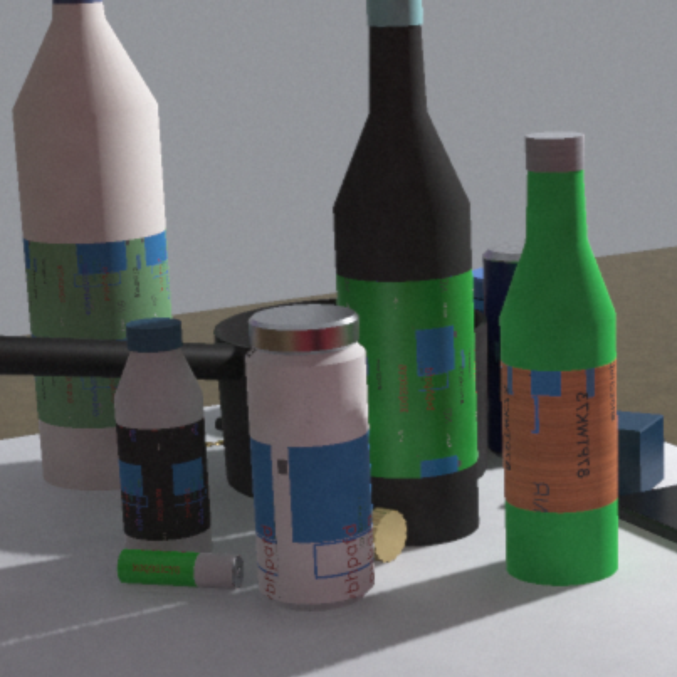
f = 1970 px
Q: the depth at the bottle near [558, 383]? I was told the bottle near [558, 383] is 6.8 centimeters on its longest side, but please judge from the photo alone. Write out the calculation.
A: Actual span ≈ 23.4 cm
Opposite edges: (556, 131), (561, 585)
Span in the image = √((561 − 556)² + (585 − 131)²) = 454 px
Distance from the camera = focal length × actual span ÷ span in the image = 1970 × 23.4 ÷ 454 = 101.5 cm
